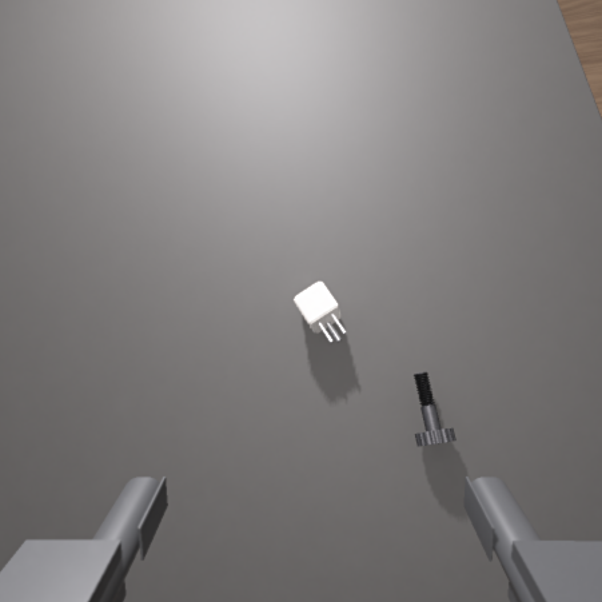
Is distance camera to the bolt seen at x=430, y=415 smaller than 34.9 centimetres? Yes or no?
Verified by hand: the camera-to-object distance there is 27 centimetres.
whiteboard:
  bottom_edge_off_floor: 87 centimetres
Yes.
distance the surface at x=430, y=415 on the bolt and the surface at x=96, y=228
Approx. 28.3 centimetres.
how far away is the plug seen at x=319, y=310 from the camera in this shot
Approx. 28.6 centimetres.
